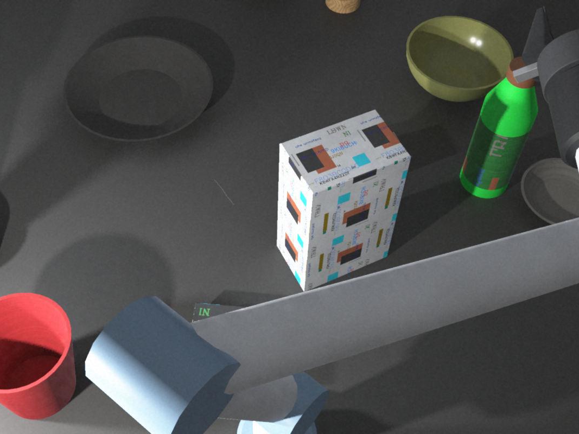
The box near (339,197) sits 26.4 inches from the camera.
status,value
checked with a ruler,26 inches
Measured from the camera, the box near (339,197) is 26 inches away.
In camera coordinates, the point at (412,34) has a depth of 36.2 inches.
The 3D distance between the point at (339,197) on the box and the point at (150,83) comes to 14.3 inches.
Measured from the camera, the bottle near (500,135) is 30 inches away.
